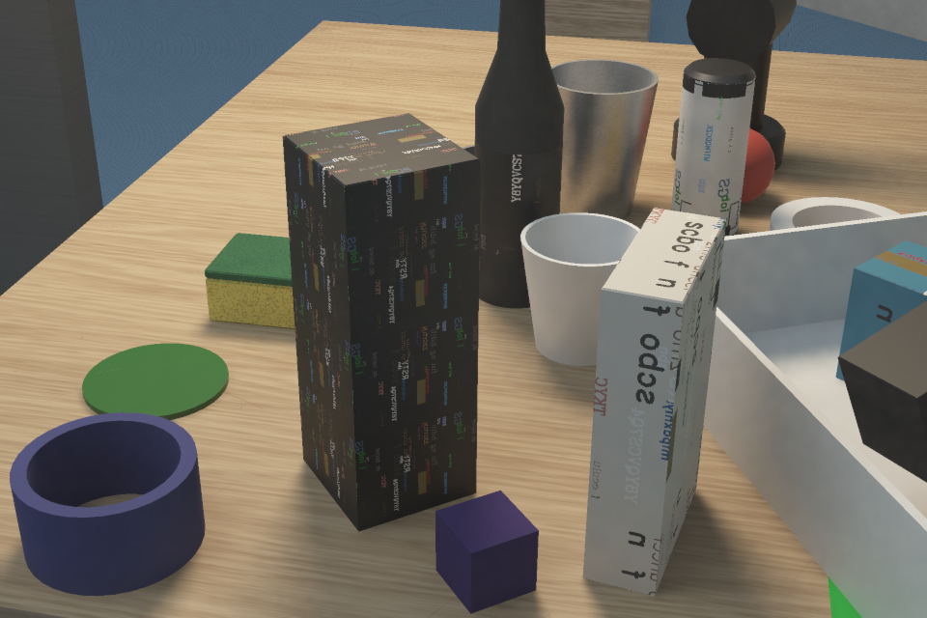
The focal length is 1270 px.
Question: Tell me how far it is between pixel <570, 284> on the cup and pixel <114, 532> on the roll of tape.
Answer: 31.8 cm

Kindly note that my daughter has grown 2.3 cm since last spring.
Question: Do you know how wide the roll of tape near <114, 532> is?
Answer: 8.9 cm

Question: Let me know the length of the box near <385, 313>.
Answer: 21.1 cm

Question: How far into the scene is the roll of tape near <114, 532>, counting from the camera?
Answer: 61.2 cm

